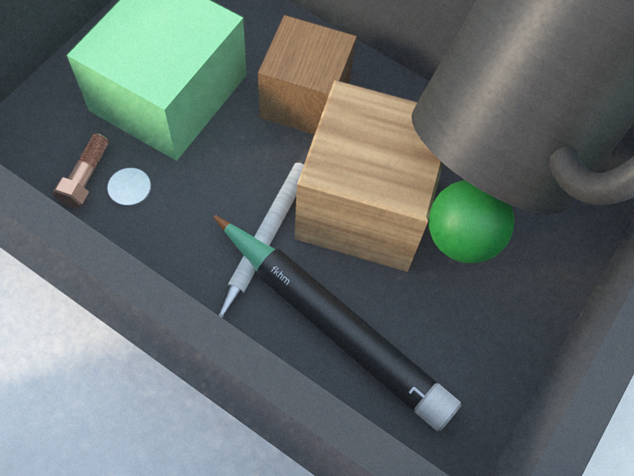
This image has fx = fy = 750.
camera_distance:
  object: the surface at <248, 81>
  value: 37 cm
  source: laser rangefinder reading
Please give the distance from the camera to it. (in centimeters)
37 cm.
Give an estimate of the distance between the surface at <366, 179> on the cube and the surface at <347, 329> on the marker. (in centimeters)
6.1 cm.
